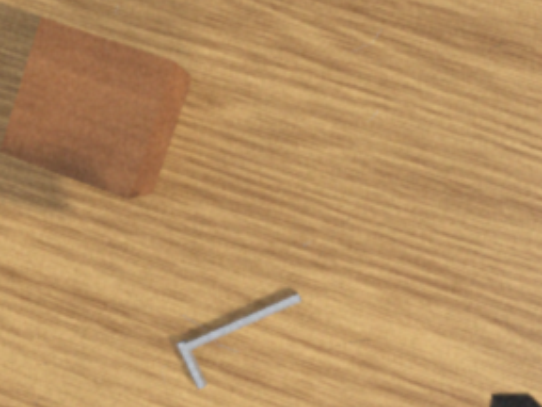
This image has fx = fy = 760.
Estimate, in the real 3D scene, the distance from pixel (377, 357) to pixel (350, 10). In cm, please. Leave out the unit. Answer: 9.4
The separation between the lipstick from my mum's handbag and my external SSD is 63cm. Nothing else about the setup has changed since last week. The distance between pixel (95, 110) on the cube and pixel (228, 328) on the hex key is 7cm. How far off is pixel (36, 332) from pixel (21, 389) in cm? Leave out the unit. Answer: 1.7
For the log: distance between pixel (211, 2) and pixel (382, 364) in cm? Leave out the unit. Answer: 10.6
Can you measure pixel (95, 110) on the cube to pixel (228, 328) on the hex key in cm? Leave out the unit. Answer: 7
